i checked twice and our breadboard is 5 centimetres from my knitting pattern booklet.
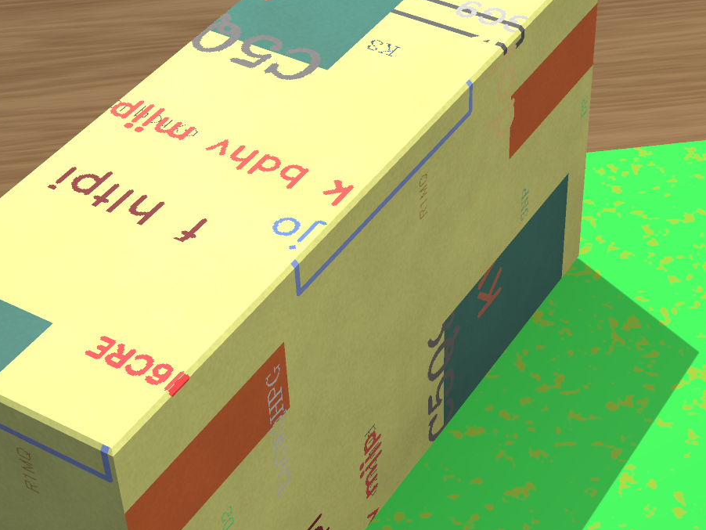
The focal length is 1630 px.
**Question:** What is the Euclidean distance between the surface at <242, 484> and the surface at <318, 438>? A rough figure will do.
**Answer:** 3 centimetres

